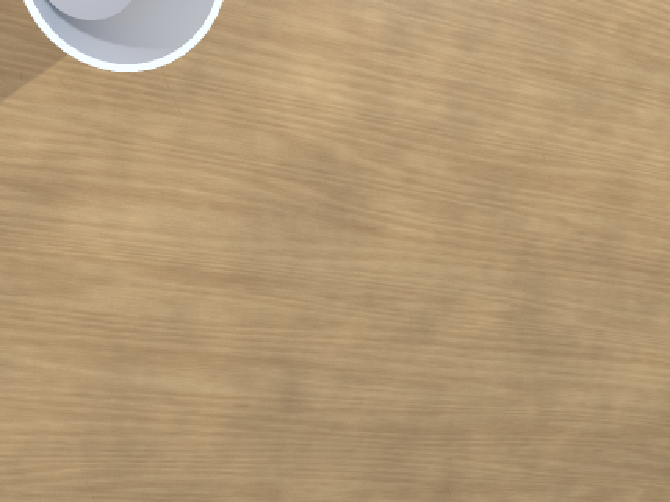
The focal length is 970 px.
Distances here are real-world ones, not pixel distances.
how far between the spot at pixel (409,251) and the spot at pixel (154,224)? 0.15 m
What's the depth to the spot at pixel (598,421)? 0.649 m
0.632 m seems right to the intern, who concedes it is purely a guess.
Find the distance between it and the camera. 0.649 m
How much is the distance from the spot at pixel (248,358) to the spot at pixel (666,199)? 0.286 m
